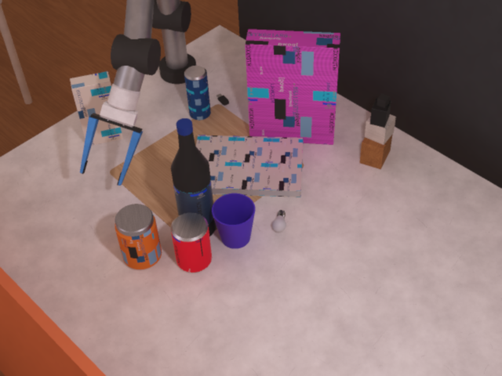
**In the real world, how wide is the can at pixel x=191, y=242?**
0.07 meters

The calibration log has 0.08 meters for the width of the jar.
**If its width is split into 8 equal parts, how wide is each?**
0.01 meters

